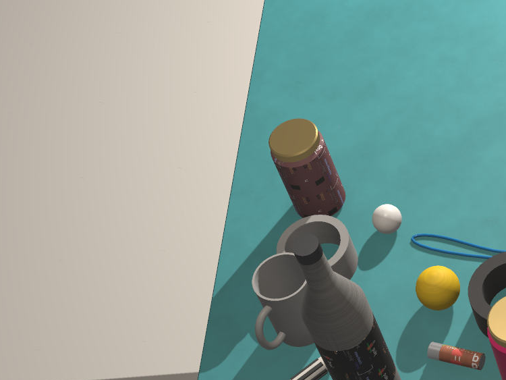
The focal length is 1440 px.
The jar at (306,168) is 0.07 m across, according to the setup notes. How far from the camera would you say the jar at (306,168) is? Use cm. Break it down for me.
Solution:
True size: about 7.0 cm (your figure)
Opposite edges: (282, 179), (331, 159)
Size in pixels = sqrt((331 - 282)^2 + (179 - 159)^2) = 53 px
Depth = focal length * true size / size in pixels = 1440 * 7.0 / 53 = 190.2 cm
